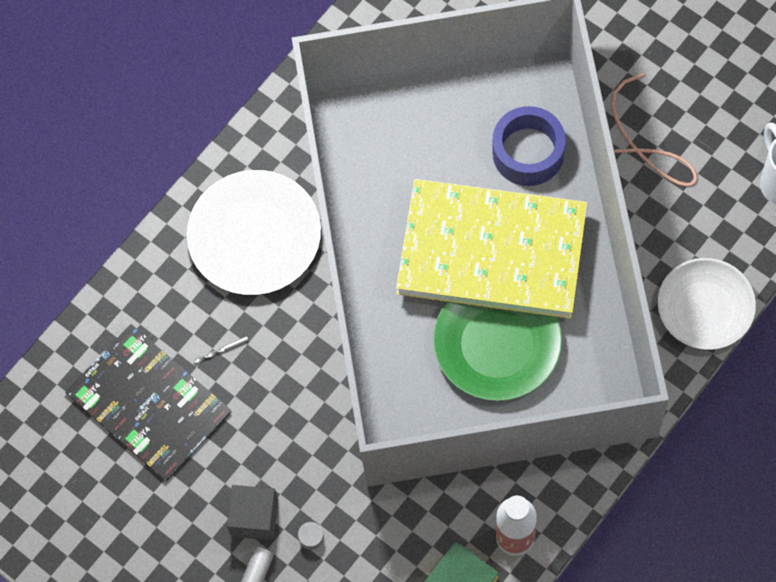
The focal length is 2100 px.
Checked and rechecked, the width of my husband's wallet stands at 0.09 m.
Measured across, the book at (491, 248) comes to 0.17 m.
